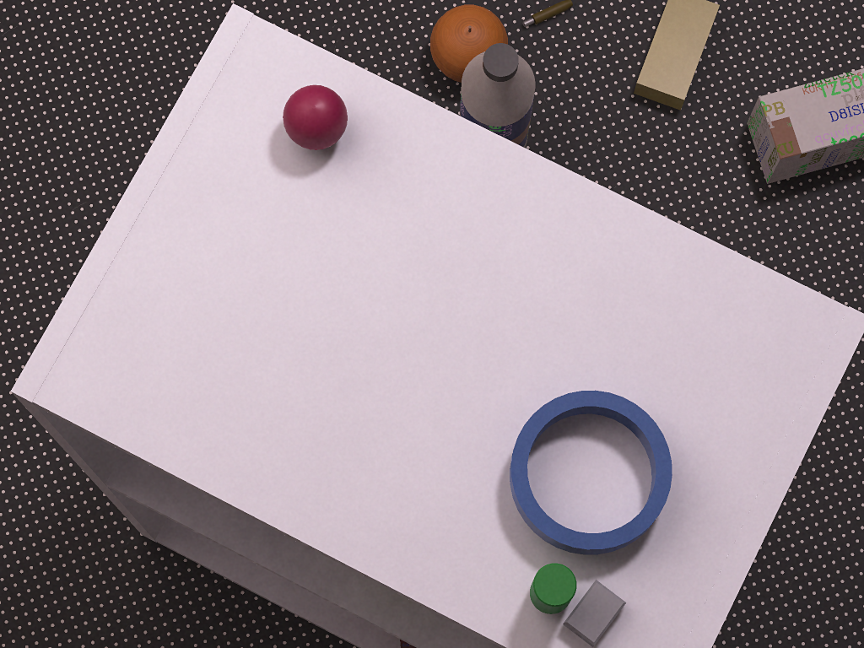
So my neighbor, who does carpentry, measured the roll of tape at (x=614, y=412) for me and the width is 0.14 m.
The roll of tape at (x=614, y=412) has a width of 0.14 m.
